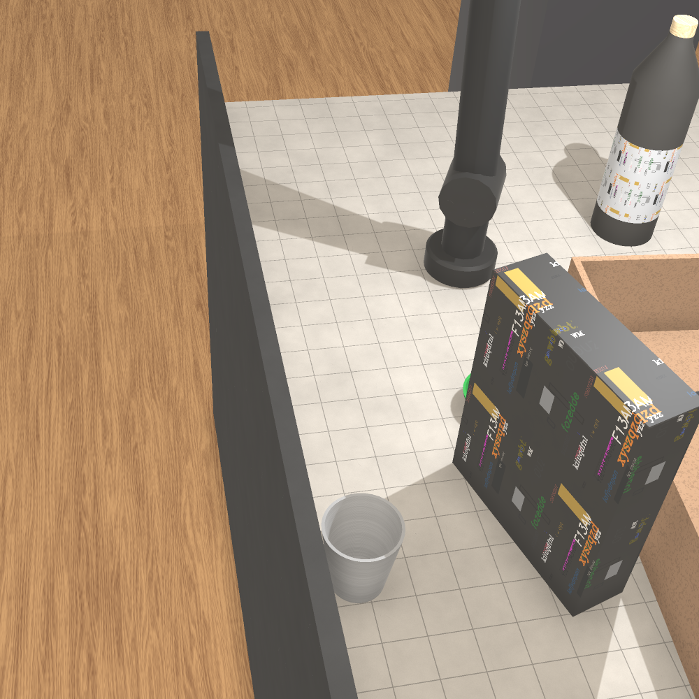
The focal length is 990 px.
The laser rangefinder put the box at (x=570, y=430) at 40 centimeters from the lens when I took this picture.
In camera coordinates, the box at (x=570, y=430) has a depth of 40 centimeters.
